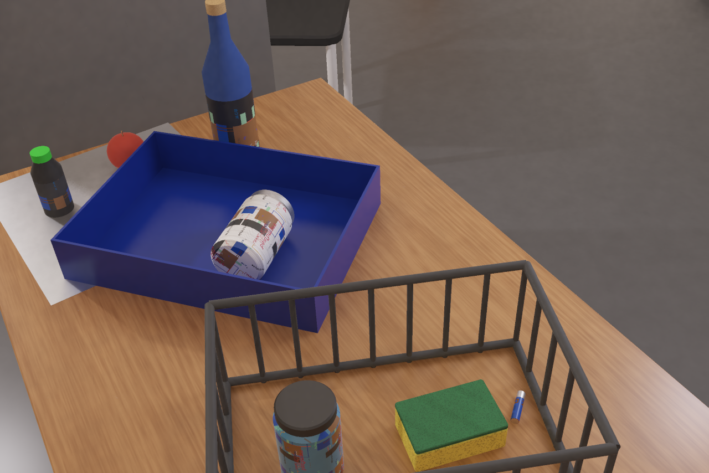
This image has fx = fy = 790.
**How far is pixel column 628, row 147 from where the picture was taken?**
248.1 centimeters

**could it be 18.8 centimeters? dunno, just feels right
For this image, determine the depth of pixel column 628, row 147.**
248.1 centimeters

